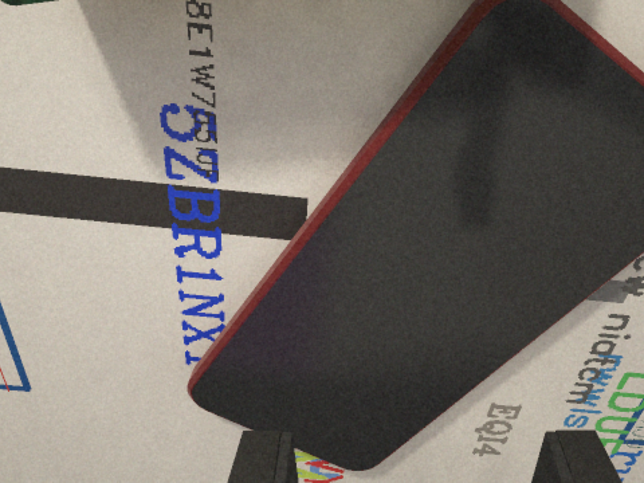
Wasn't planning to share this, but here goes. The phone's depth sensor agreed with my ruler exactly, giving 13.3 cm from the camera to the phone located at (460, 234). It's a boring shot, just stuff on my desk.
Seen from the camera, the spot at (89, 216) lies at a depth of 14.8 cm.
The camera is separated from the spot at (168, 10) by 11.6 cm.
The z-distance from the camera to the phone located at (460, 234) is 13.3 cm.
